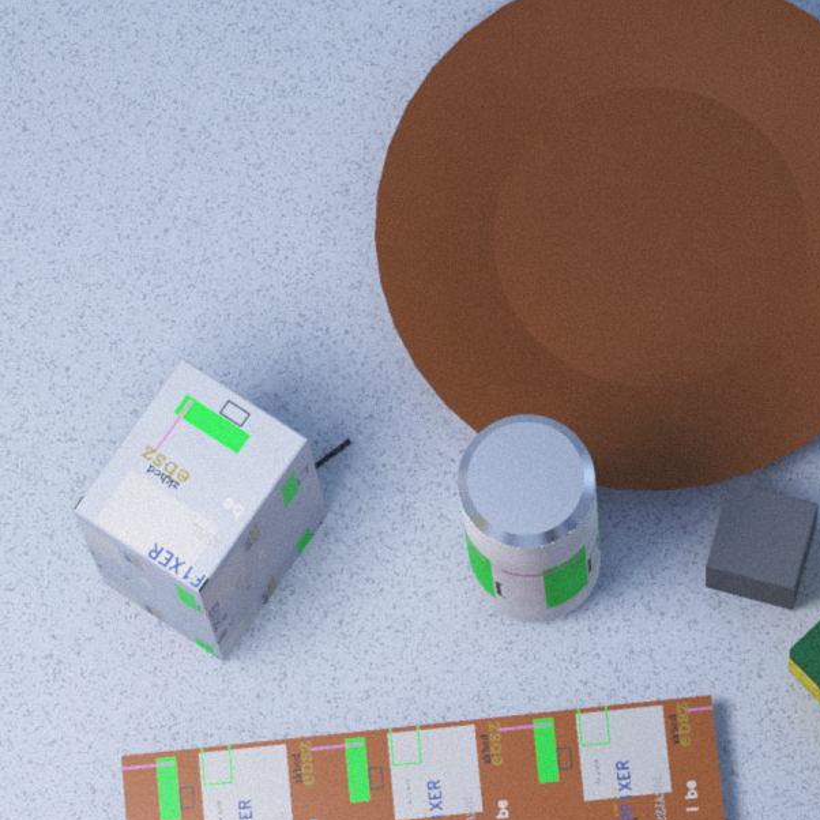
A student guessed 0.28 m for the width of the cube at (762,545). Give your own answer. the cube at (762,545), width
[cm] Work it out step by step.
Depth: about 226.3 cm
Opposite edges: (716, 533), (806, 557)
Apparent size = sqrt((806 - 716)^2 + (557 - 533)^2) = 93 px
Focal length: about 5650 px
Physical size = depth * apparent size / focal length = 226.3 * 93 / 5650 = 3.7 cm
